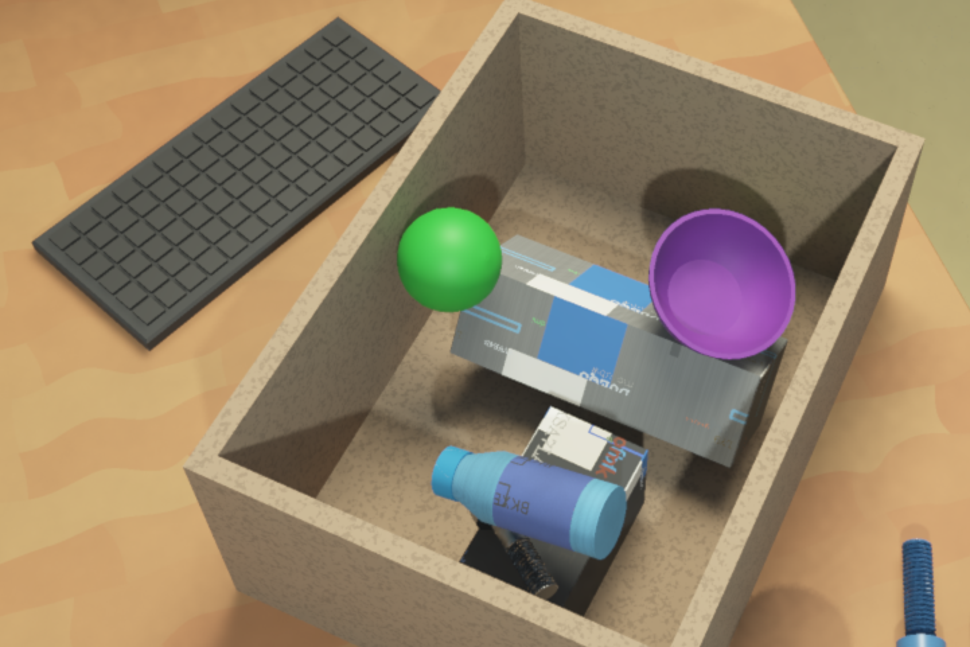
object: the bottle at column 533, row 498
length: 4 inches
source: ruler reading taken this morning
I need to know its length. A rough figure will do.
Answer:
4 inches
